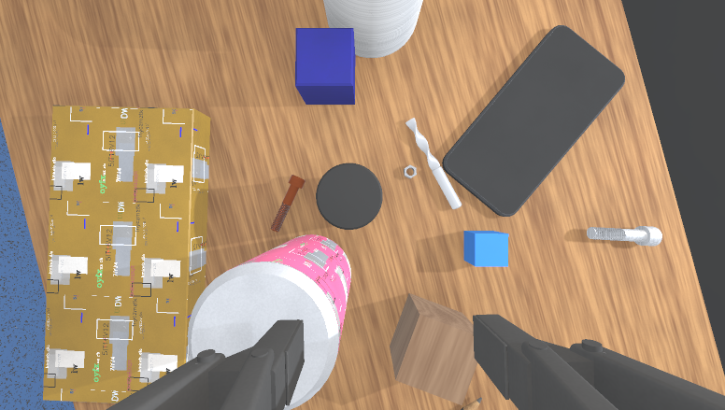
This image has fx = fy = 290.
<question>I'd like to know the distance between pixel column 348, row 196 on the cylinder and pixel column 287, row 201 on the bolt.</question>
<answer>They're about 78 millimeters apart.</answer>
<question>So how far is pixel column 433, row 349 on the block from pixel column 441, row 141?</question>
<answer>Around 158 millimeters, point to point.</answer>
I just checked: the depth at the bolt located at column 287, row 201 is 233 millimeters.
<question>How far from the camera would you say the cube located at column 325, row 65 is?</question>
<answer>It's 202 millimeters away.</answer>
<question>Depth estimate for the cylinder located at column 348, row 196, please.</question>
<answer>175 millimeters.</answer>
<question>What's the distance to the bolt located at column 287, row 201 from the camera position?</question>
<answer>It's 233 millimeters away.</answer>
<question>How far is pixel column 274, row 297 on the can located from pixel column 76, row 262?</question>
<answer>I get 207 millimeters.</answer>
